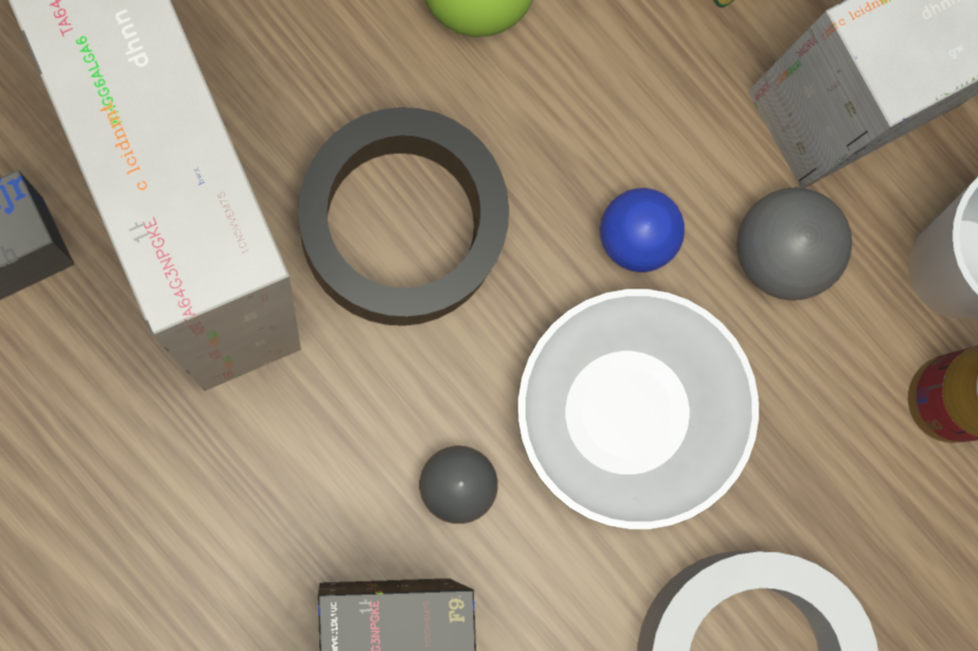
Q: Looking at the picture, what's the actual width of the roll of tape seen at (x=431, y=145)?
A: Maybe 10.4cm.
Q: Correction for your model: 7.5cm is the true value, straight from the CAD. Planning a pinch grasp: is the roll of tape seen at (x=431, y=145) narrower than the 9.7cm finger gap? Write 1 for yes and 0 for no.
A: 1
